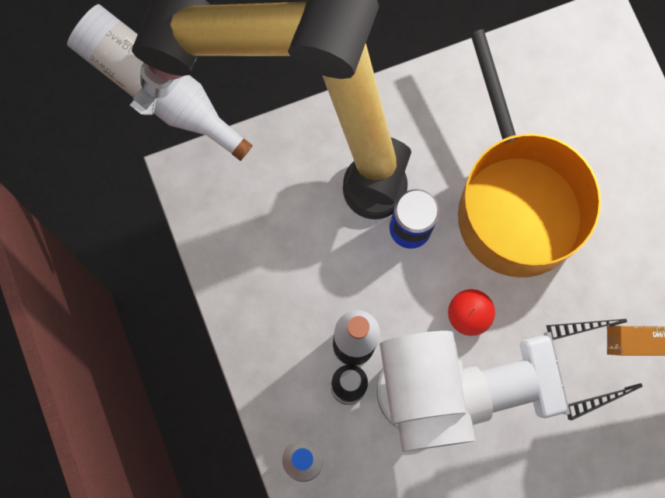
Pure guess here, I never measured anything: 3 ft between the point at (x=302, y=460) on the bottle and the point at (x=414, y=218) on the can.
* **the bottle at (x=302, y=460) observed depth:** 5.2 ft.
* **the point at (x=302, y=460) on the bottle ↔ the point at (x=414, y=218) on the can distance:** 1.3 ft.
